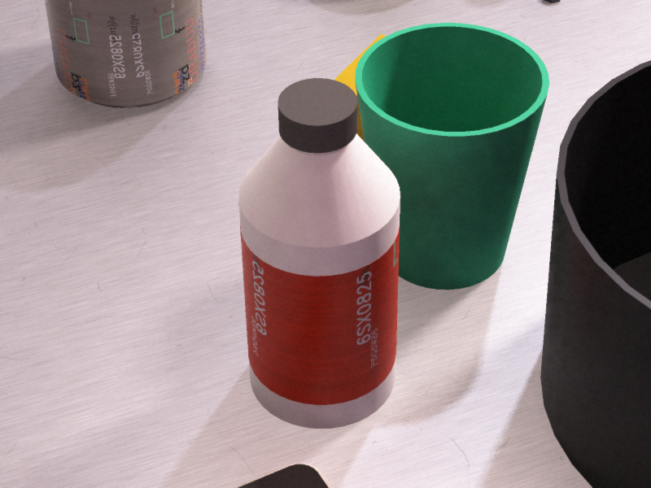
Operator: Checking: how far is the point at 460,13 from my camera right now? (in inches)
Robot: Roughly 35.2 inches from the viewpoint.
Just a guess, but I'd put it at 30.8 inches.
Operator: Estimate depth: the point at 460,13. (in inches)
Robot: About 35.2 inches.
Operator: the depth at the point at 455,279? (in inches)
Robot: Roughly 28.2 inches.
